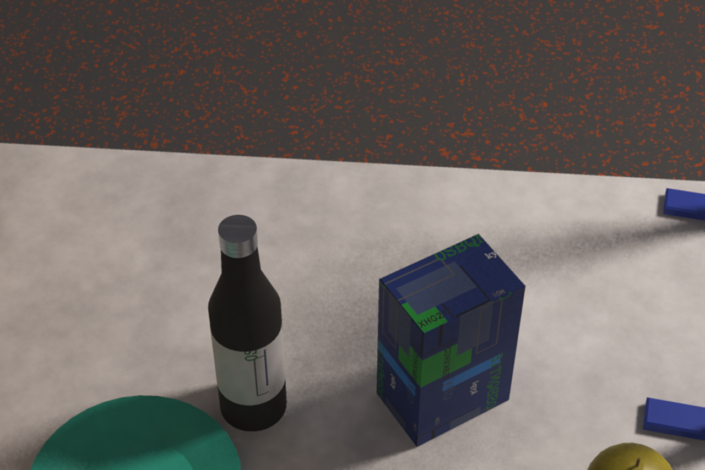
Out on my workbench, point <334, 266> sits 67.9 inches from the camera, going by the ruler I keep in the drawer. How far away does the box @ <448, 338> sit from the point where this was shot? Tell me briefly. The camera sees the box @ <448, 338> at a depth of 55.8 inches.
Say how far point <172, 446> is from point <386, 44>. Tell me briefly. Measured in 3D, the distance from point <172, 446> to point <386, 44> is 74.4 inches.
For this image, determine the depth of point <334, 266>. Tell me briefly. The range from the camera to point <334, 266> is 67.9 inches.
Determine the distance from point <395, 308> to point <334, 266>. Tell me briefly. The Euclidean distance from point <395, 308> to point <334, 266> measures 12.1 inches.
